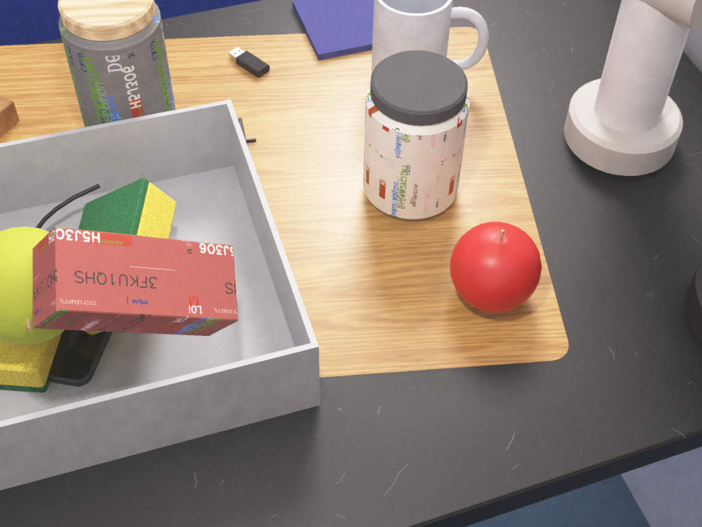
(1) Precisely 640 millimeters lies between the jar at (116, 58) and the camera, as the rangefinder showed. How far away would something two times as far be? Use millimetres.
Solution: 1280
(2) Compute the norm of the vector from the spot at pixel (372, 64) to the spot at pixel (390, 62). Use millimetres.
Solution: 124
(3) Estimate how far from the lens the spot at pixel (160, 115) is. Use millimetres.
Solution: 667
